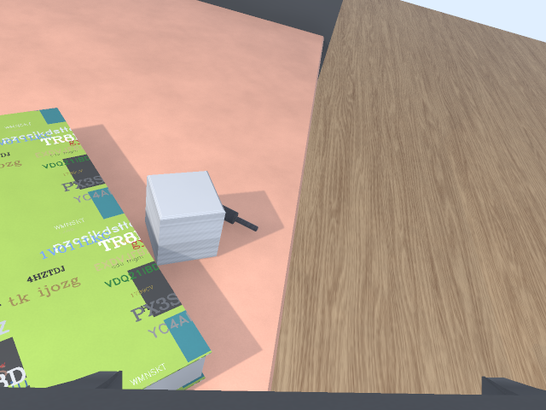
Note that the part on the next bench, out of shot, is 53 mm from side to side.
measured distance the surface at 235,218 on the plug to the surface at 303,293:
1075 mm
